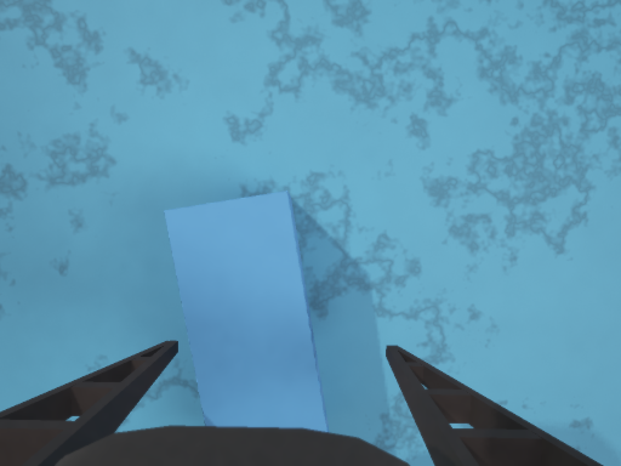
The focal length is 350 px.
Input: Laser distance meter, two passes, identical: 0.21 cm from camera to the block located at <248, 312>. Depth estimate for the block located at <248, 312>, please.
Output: I think there's been a mix-up: it looks like 12.4 cm, not 0.21 cm.
